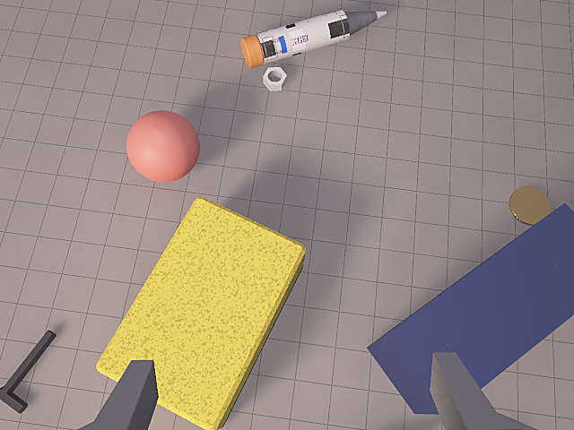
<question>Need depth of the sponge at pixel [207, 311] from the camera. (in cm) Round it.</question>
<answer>It's about 25cm away.</answer>
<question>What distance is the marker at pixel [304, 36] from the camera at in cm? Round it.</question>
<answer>33cm.</answer>
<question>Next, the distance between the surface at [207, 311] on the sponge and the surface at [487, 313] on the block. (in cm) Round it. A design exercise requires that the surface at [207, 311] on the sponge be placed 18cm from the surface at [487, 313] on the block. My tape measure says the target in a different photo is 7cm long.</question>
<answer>13cm</answer>
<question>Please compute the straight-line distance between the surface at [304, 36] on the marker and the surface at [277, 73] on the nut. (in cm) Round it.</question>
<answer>It comes to 3cm.</answer>
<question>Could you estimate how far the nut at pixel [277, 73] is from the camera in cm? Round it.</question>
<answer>Approximately 34cm.</answer>
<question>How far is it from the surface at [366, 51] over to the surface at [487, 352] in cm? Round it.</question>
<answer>I'd say 21cm.</answer>
